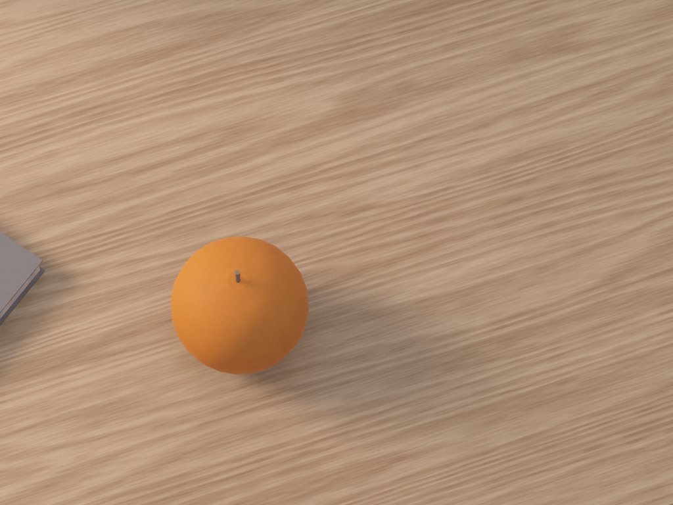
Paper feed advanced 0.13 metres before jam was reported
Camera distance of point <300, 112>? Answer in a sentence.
Measured from the camera, point <300, 112> is 1.33 metres away.
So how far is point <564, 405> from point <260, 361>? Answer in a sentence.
In the real scene, point <564, 405> and point <260, 361> are separated by 0.16 metres, point to point.
